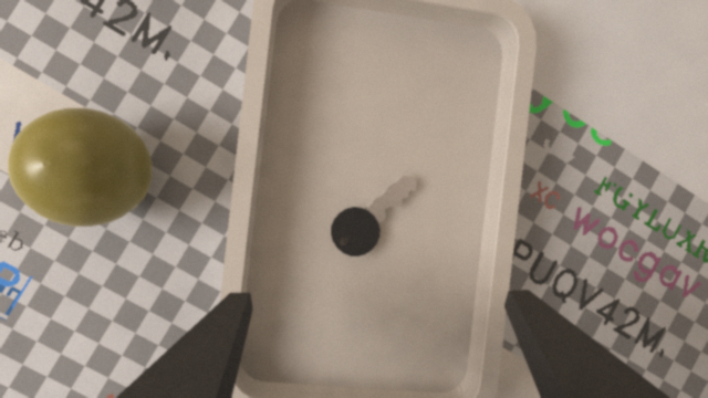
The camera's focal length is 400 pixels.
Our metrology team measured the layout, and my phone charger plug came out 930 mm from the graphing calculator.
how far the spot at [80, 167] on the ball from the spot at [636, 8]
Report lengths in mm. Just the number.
244
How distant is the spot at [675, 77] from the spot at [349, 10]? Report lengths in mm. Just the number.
160
